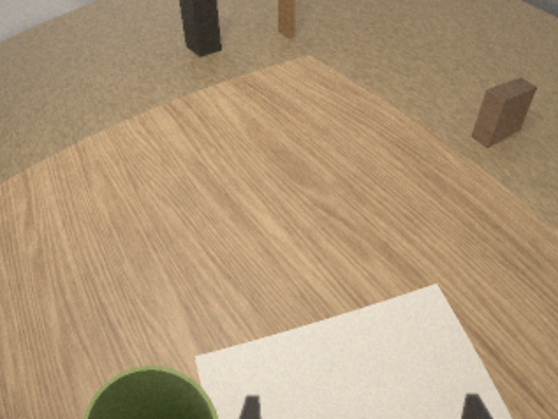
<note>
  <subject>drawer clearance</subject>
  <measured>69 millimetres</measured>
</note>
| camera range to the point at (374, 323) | 366 millimetres. |
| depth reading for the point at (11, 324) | 376 millimetres. |
